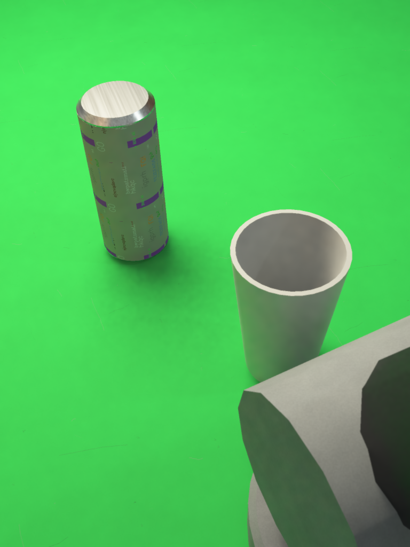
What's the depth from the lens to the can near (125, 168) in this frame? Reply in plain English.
The z-distance from the camera to the can near (125, 168) is 43.2 centimetres.
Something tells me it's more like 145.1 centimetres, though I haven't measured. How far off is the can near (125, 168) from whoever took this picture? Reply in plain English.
In camera coordinates, the can near (125, 168) has a depth of 43.2 centimetres.
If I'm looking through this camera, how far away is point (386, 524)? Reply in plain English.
The camera is separated from point (386, 524) by 22.1 centimetres.
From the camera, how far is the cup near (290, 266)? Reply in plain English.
The z-distance from the camera to the cup near (290, 266) is 40.8 centimetres.
